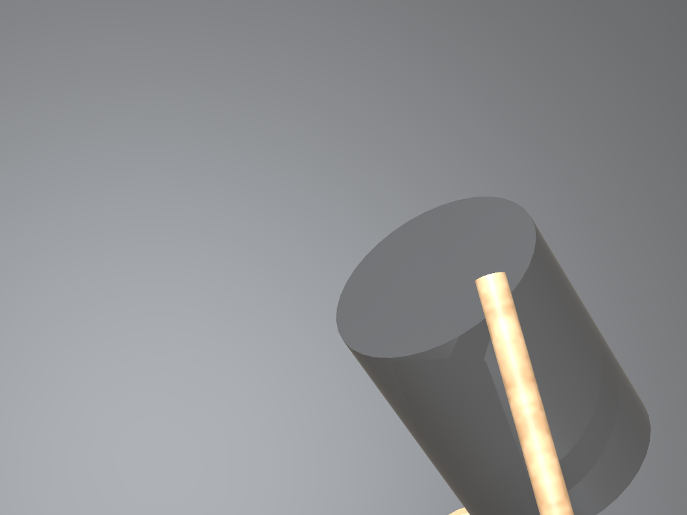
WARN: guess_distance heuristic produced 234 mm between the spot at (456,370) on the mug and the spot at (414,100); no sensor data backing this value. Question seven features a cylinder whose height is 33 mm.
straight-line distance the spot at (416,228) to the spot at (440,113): 225 mm
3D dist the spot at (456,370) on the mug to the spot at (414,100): 291 mm
